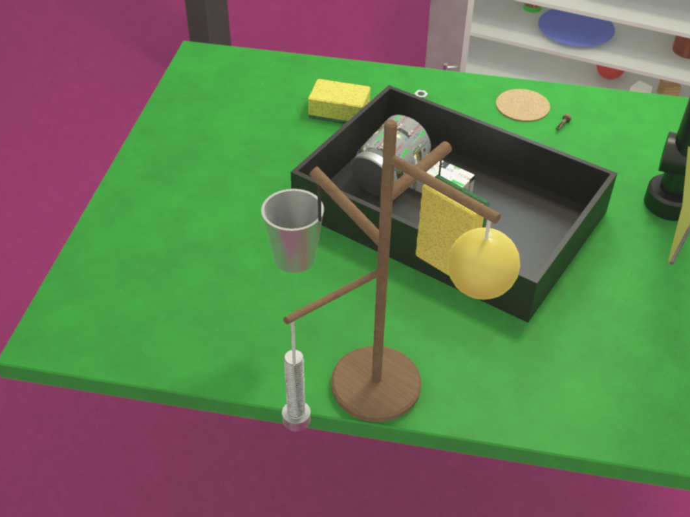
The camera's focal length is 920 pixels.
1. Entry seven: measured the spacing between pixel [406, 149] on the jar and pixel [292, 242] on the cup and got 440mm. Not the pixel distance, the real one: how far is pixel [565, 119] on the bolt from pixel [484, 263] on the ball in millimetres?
874mm
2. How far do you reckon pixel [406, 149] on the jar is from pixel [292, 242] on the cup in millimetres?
No need to estimate: it's 440mm.
